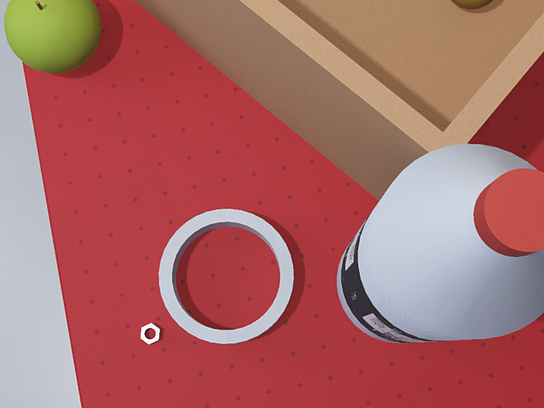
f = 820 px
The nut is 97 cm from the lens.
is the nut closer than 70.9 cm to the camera No
